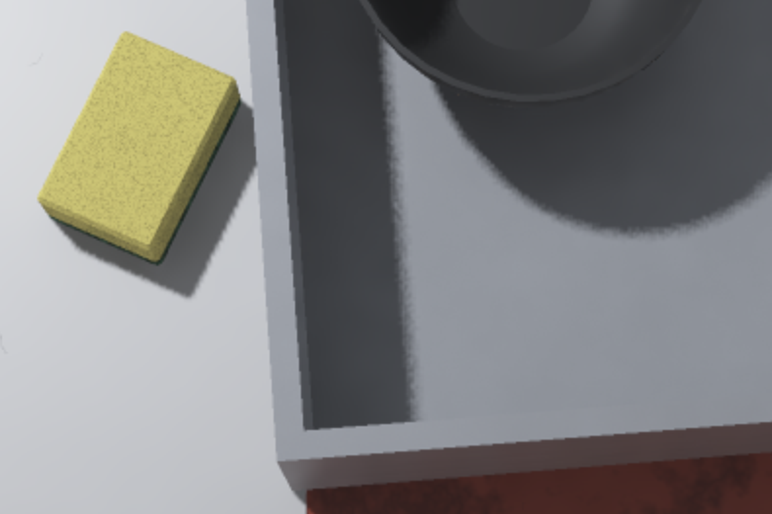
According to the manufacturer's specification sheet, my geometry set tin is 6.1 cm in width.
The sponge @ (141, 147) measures 6 cm across.
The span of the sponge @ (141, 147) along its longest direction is 9 cm.
